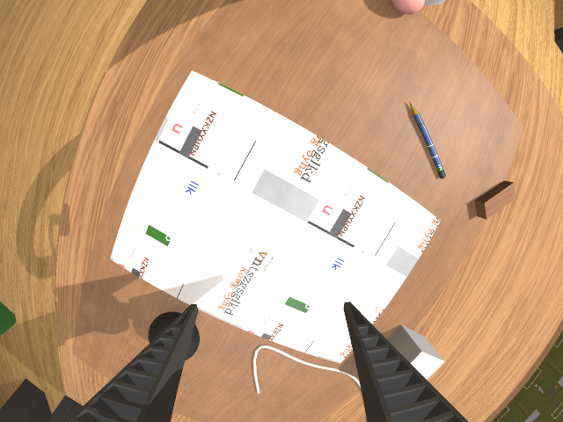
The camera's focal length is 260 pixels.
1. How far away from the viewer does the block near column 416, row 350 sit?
228 mm.
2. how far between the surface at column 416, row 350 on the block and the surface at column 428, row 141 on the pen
222 mm.
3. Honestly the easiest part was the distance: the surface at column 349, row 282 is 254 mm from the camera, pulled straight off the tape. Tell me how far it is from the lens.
254 mm.
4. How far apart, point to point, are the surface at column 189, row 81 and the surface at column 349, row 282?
250 mm.
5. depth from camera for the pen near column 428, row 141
223 mm.
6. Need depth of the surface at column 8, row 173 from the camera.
771 mm.
